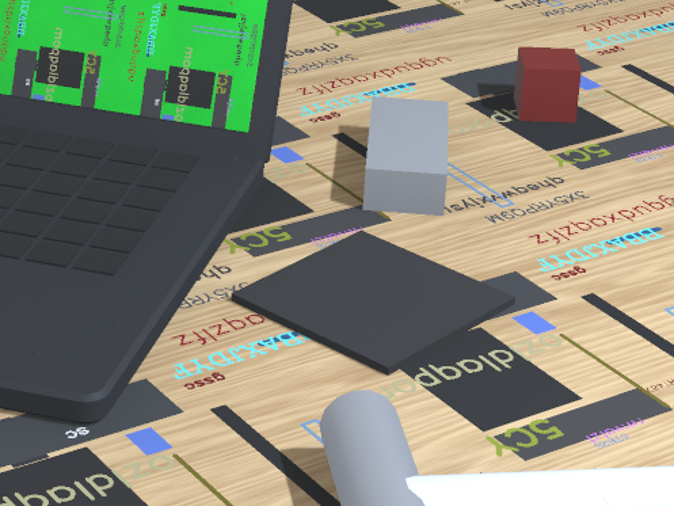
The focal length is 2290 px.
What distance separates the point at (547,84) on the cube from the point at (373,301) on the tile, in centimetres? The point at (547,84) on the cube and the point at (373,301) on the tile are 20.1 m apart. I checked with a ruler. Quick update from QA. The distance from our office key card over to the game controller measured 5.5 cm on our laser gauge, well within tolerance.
It looks closer to 20.1 cm, so I'd double-check that 20.1 m.

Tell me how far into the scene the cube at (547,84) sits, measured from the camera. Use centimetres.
102.9 cm

